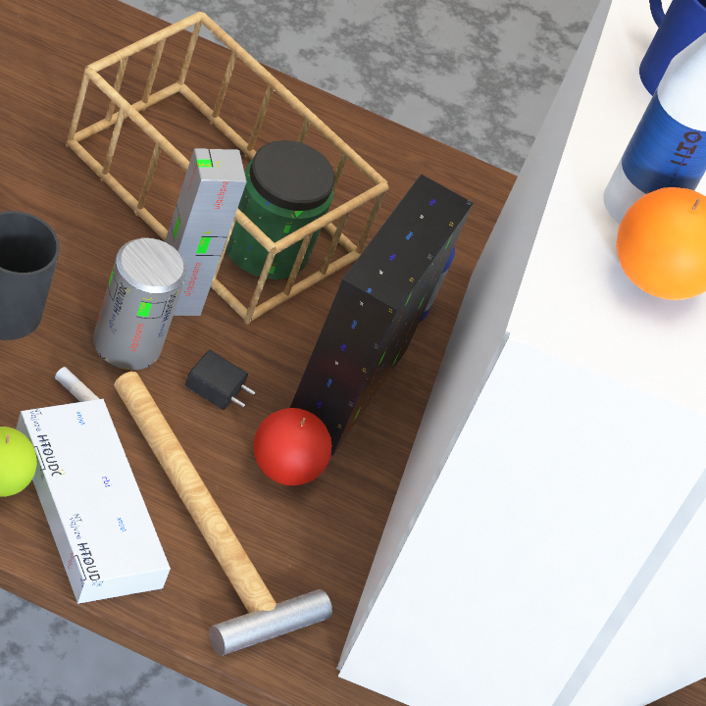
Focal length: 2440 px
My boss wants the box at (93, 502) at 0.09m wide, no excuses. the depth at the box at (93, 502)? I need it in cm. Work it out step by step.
Real size ≈ 8.6 cm
Edges: (46, 516), (136, 483)
Size in the image = √((136 − 46)² + (516 − 483)²) = 96 px
Distance = focal length × real size / size in the image = 2440 × 8.6 / 96 = 218.6 cm
